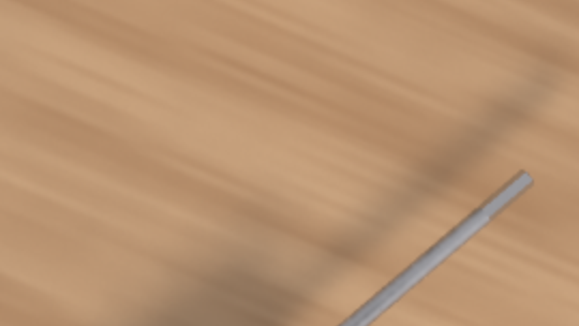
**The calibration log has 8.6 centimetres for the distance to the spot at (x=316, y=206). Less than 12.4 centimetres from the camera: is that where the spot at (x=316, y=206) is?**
Yep.

